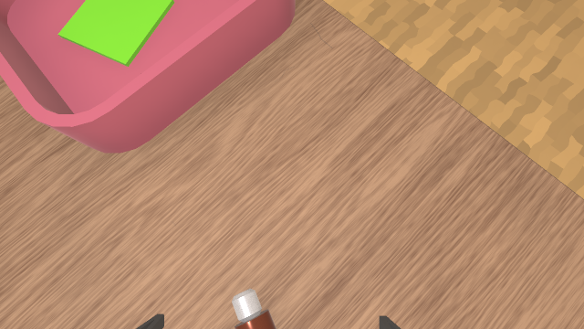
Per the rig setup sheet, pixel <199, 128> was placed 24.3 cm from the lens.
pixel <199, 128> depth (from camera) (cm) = 24.3
